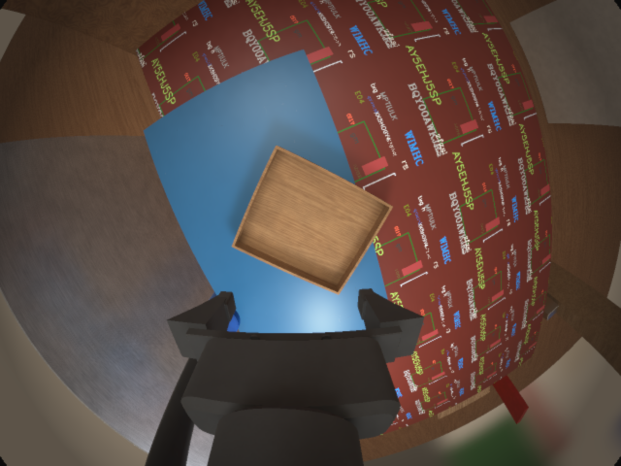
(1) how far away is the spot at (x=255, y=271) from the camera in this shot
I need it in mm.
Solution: 452mm
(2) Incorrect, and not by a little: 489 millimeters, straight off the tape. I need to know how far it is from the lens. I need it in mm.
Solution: 489mm
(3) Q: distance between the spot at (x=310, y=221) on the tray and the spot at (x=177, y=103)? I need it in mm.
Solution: 367mm
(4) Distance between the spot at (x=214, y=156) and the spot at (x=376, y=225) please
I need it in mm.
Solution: 335mm
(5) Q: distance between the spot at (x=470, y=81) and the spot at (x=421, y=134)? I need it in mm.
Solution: 191mm
